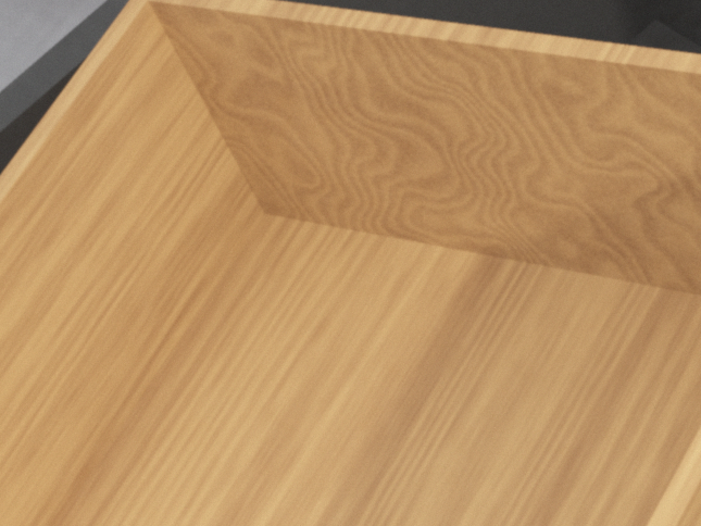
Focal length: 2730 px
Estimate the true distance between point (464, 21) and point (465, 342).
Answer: About 12.1 centimeters
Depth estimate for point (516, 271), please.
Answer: About 55.1 centimeters
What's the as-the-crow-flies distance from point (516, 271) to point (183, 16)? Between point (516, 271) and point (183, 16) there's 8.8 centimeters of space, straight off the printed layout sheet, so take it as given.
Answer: 8.8 centimeters
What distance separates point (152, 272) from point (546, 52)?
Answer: About 11.4 centimeters
